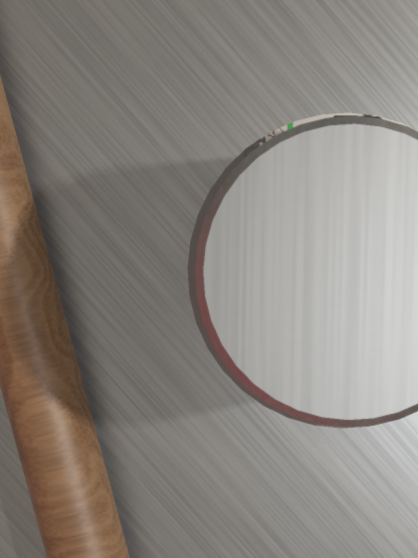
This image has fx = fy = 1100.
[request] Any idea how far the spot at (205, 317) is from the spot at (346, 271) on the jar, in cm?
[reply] 3.3 cm
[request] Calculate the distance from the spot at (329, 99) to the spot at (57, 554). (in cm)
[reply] 16.5 cm
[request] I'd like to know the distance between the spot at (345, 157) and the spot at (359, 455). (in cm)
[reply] 13.9 cm
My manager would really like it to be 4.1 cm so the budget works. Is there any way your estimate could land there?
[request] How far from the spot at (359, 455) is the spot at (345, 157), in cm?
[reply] 13.9 cm
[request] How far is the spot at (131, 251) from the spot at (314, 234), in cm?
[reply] 12.2 cm
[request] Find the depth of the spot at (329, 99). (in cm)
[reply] 35 cm
